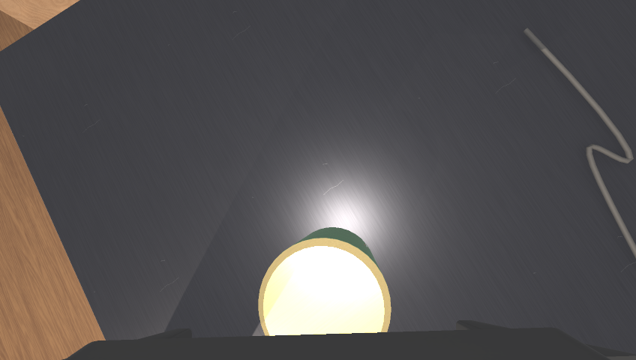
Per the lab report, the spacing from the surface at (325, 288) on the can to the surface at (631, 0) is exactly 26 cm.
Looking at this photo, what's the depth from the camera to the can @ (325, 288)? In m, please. 0.122 meters
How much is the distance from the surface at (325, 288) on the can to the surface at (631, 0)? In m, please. 0.26 meters
